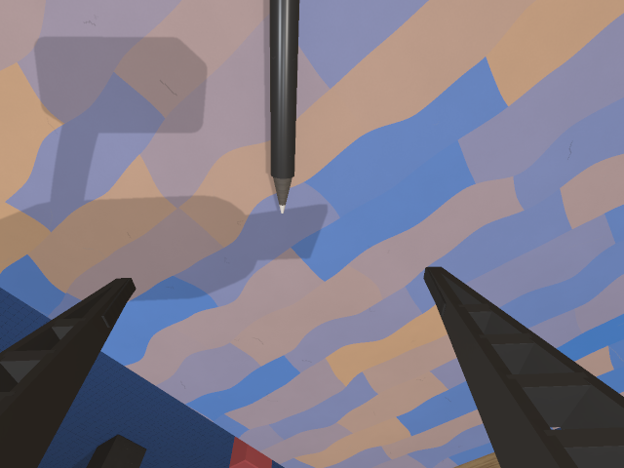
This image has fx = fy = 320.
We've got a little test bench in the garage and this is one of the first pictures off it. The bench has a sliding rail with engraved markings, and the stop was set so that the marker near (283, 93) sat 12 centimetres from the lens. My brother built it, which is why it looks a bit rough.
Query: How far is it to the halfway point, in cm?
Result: 6
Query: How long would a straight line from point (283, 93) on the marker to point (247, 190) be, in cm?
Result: 5
